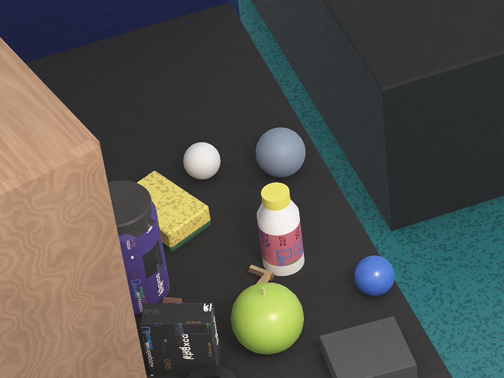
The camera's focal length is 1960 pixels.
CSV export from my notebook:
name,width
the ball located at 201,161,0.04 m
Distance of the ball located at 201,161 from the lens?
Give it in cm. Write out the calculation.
Real span ≈ 4.0 cm (from the question)
Opposite edges: (185, 169), (218, 152)
Span in pixels = √((218 - 185)² + (169 - 152)²) = 37 px
Depth = focal length × real span / span in pixels = 1960 × 4.0 / 37 = 211.9 cm
